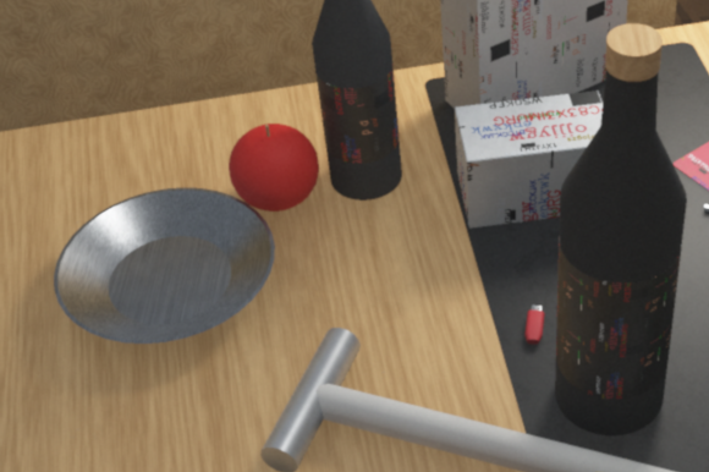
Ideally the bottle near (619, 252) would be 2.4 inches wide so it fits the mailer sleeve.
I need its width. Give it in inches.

2.9 inches

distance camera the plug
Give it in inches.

37.3 inches

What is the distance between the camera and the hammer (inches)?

33.5 inches

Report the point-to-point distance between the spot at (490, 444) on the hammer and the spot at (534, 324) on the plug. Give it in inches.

4.9 inches

